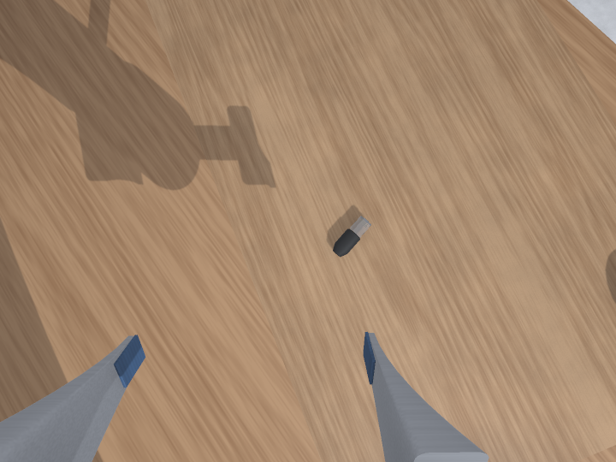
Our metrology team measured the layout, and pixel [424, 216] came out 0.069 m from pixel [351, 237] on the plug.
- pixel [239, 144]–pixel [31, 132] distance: 0.208 m
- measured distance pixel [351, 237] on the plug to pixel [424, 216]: 0.069 m
